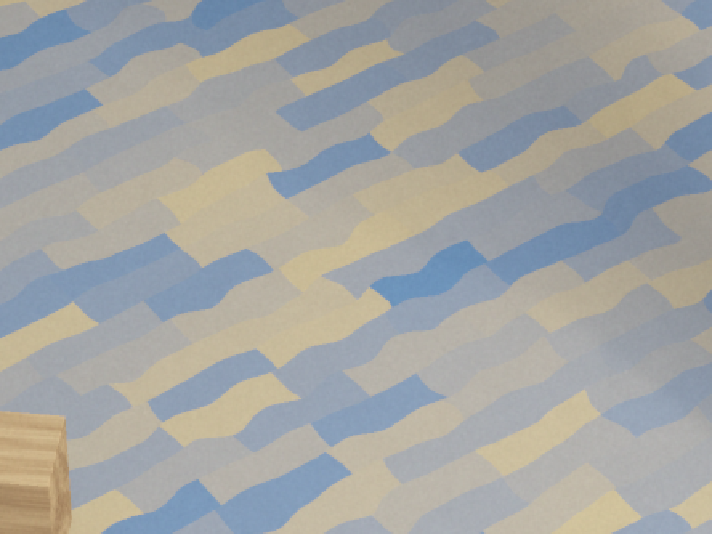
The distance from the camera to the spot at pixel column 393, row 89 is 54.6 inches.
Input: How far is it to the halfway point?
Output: 27.3 inches
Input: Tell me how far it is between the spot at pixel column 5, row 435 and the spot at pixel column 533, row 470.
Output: 8.1 inches
